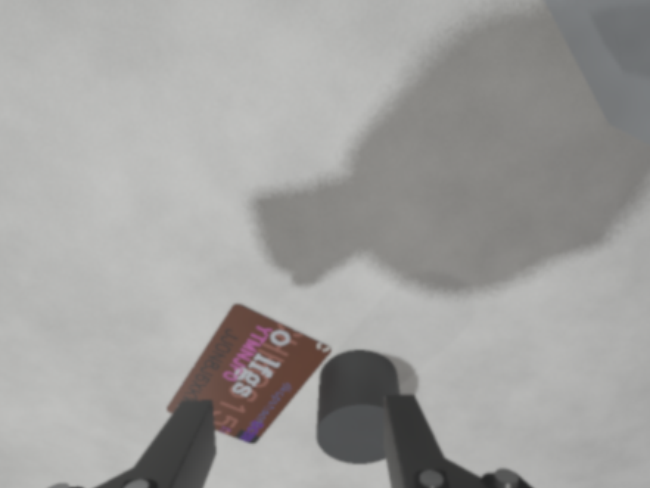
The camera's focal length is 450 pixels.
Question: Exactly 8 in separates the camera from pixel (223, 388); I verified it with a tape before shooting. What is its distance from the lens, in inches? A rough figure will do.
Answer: 8 in

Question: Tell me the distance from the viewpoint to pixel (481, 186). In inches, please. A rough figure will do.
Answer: 6 in

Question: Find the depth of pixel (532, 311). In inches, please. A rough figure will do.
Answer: 7 in

